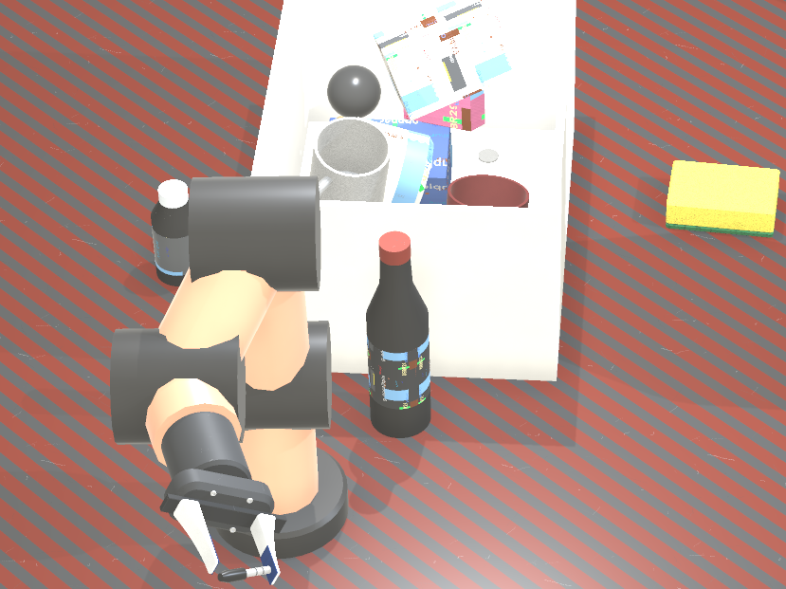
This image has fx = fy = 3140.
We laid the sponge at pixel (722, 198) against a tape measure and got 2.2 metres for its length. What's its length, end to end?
That 2.2 metres doesn't fit this picture. I'd estimate 0.11 metres.
